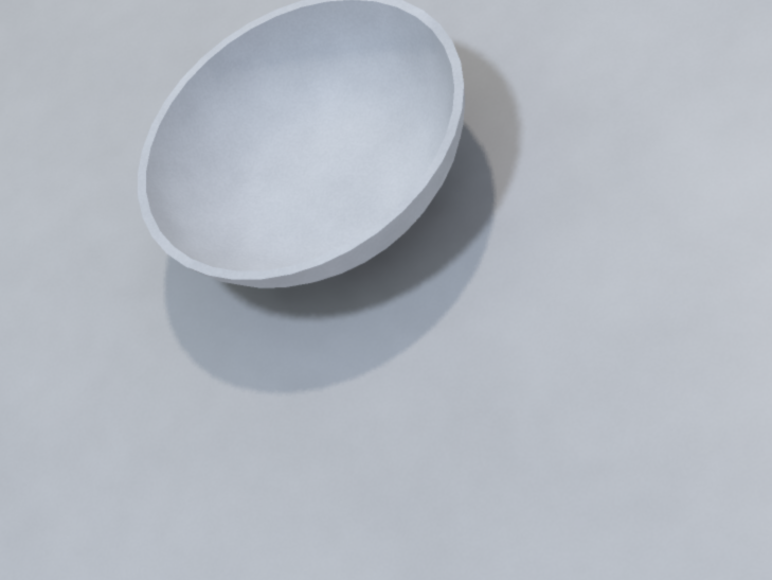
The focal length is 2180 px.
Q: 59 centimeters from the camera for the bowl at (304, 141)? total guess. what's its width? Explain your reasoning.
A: Distance ~ 66.5 cm
Edge pixels: (170, 255), (442, 29)
Apparent size = sqrt((442 - 170)**2 + (255 - 29)**2) = 354 px
True size = distance * apparent size / focal length = 66.5 * 354 / 2180 = 10.8 cm
